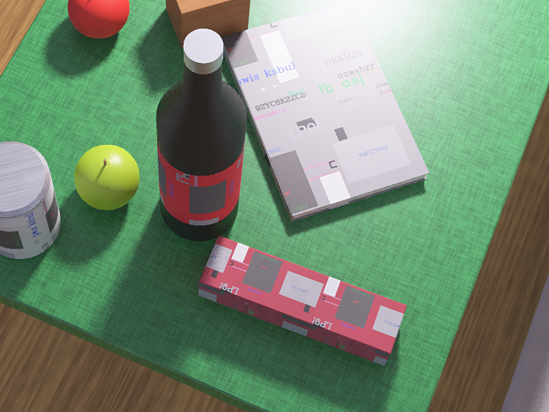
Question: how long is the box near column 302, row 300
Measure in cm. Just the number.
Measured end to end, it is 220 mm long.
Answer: 22

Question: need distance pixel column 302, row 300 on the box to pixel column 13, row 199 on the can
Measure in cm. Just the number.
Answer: 32.9

